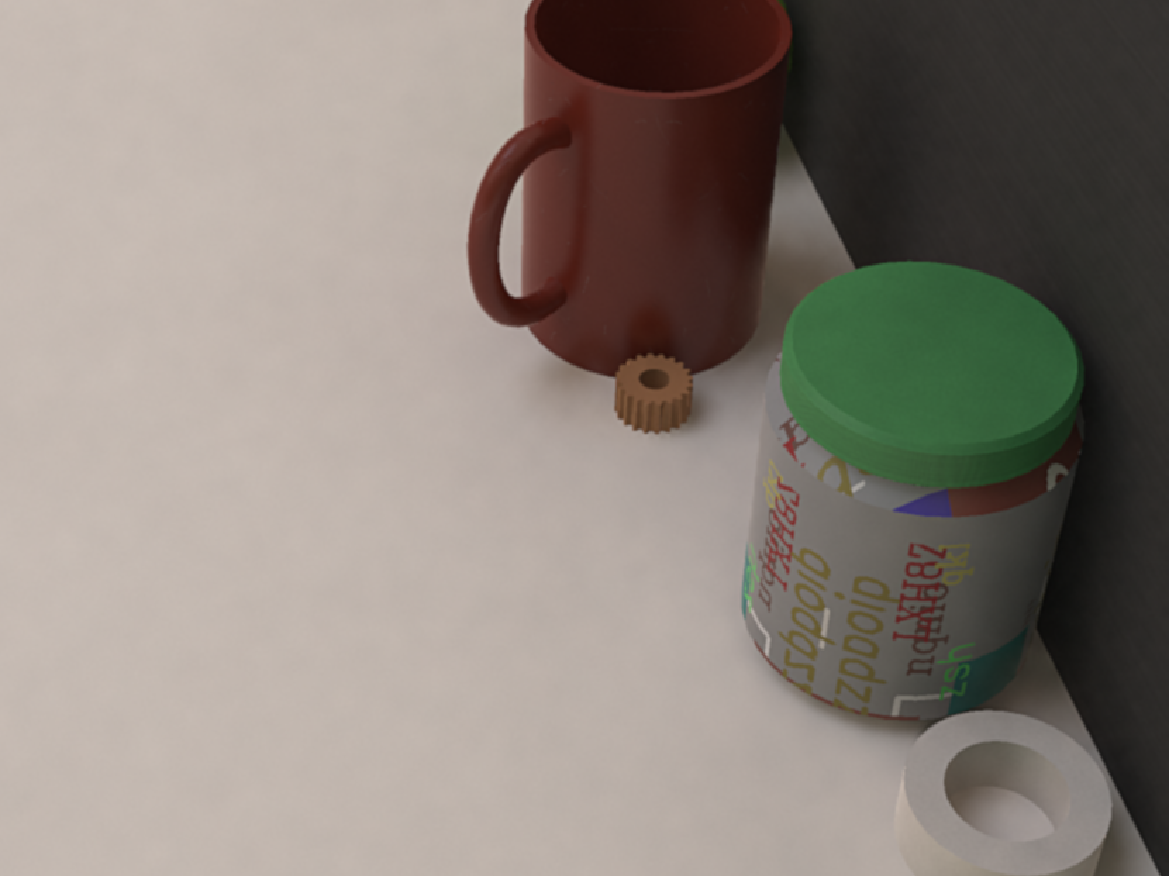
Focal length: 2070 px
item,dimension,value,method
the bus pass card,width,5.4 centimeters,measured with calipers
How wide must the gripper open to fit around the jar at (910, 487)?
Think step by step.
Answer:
Depth ≈ 54.1 cm
Endpoints: (758, 453), (1059, 528)
Span in pixels = √((1059 - 758)² + (528 - 453)²) = 310 px
Physical span = depth · span in pixels / focal length = 54.1 · 310 / 2070 = 8.1 cm
